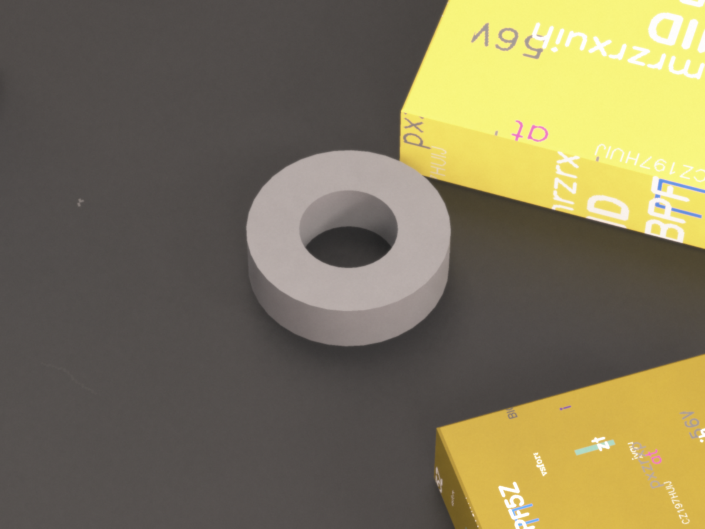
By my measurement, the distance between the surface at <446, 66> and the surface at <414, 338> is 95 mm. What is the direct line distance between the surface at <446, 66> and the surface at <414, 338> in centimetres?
9.5cm
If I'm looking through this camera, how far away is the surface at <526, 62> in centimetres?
85.6cm
